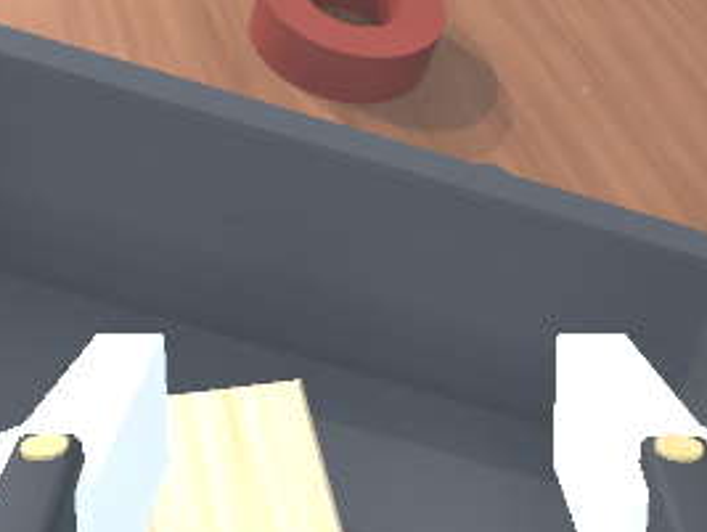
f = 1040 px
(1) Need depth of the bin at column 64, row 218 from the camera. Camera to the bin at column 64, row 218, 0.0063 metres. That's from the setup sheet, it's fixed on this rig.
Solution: I think there's been a mix-up: it looks like 0.22 metres, not 0.0063 metres.
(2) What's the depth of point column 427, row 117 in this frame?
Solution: 0.31 metres
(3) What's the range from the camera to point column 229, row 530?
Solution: 0.17 metres
